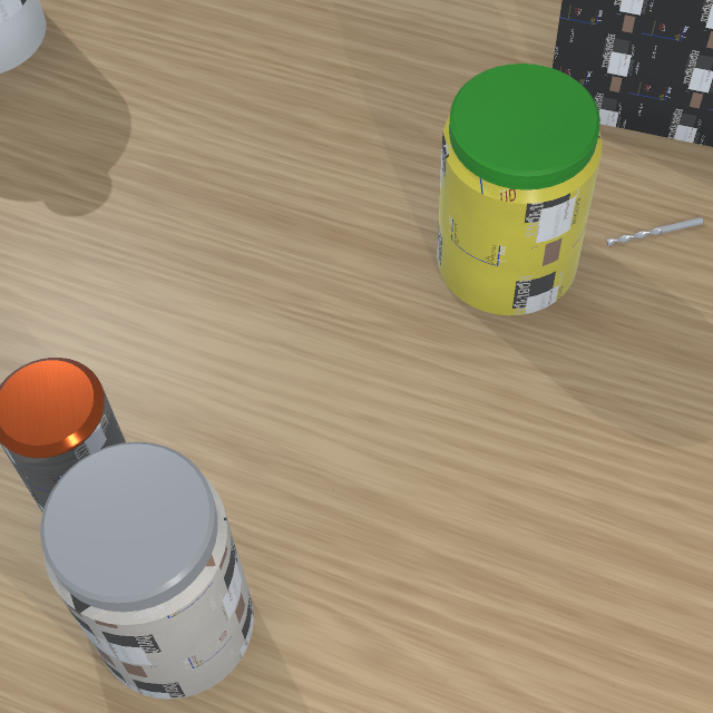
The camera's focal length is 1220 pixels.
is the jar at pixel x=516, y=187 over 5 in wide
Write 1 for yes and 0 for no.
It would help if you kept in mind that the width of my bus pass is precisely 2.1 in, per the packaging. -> 0
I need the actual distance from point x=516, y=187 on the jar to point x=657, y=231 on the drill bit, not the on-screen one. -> 6.6 in
